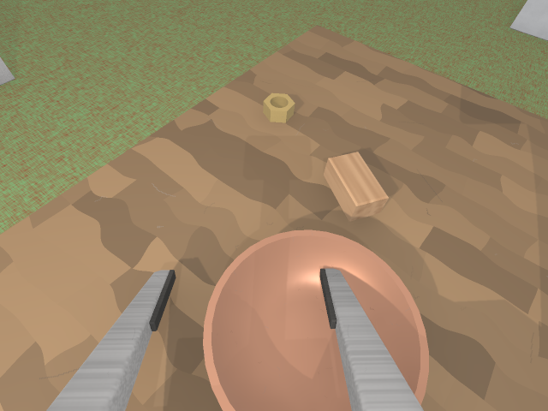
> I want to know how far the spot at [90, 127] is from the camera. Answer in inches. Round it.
Its depth is about 44 inches.
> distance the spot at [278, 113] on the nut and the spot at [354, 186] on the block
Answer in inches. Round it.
~3 inches
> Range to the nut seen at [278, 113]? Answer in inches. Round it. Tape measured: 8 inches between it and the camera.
I'll go with the given 8 inches.
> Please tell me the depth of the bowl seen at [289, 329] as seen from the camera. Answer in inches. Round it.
Depth: 5 inches.
